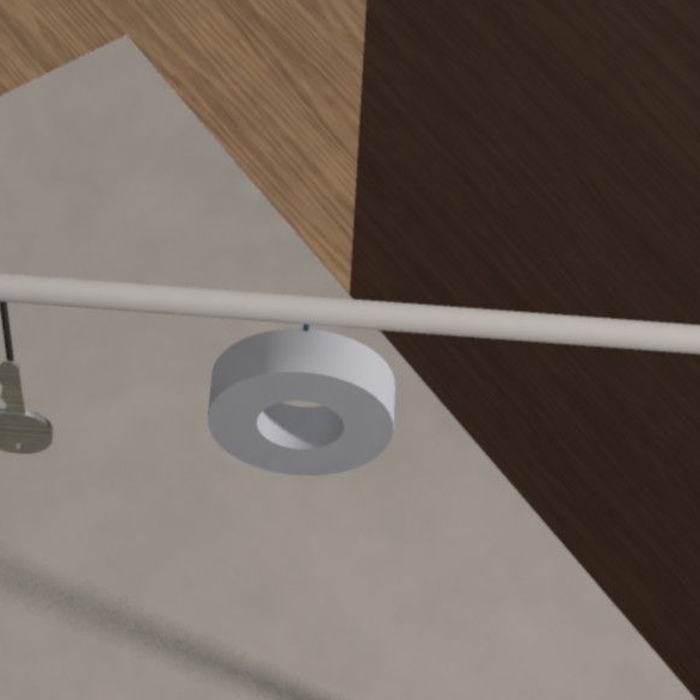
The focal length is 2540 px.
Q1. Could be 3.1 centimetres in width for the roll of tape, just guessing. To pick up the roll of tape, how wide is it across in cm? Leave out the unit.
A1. 6.7

